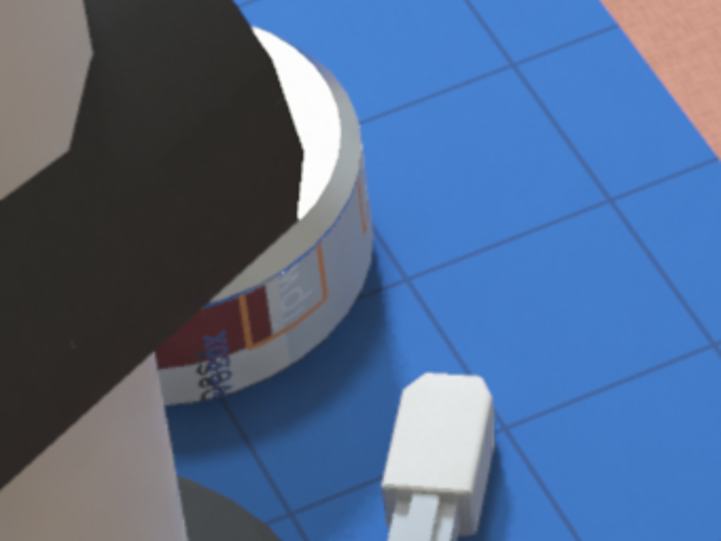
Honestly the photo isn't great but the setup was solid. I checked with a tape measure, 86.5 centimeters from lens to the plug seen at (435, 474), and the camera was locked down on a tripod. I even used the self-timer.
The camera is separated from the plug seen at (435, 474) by 86.5 centimeters.
